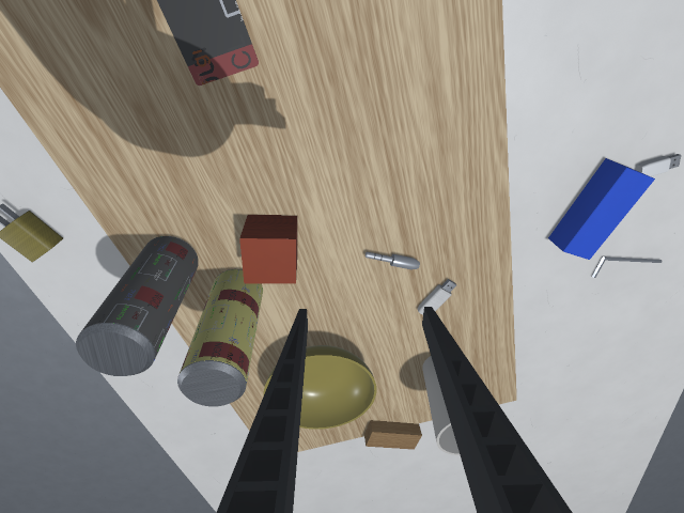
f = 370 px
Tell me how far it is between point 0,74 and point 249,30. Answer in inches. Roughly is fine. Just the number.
8

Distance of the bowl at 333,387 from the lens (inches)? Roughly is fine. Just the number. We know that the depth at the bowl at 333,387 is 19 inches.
19

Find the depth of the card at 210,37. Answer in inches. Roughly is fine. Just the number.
11

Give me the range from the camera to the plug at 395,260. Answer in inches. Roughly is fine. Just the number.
15

